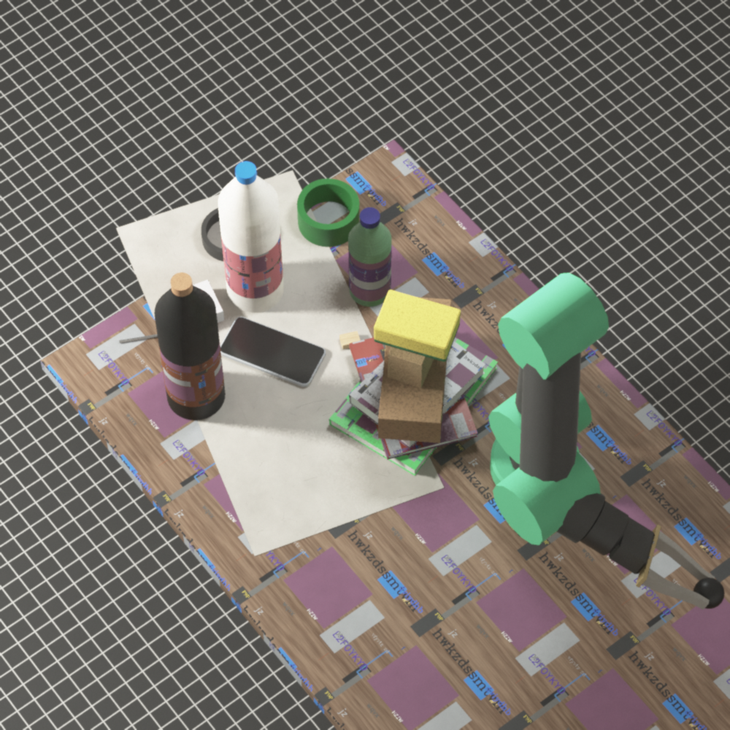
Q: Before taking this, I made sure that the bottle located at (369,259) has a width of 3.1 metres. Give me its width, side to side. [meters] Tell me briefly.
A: 3.1 metres can't be right. It looks like about 0.06 metres.
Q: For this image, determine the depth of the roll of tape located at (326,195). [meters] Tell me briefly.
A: The depth is 3.6 metres.
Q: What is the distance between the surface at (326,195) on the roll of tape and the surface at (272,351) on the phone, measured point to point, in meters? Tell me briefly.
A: Around 0.29 metres, point to point.
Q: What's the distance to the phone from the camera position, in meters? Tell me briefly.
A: Roughly 3.46 metres.
